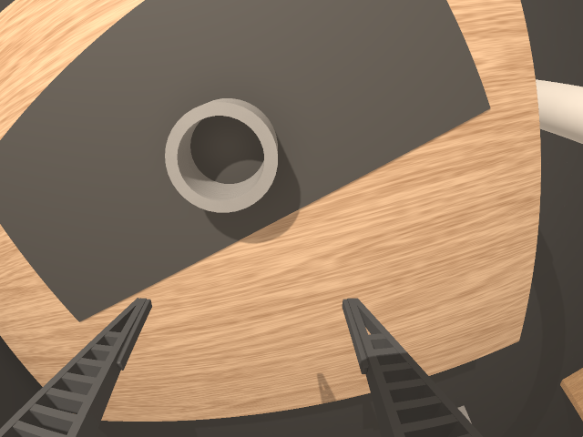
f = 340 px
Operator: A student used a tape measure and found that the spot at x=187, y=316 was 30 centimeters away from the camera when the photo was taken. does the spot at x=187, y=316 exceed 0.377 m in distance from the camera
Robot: No.
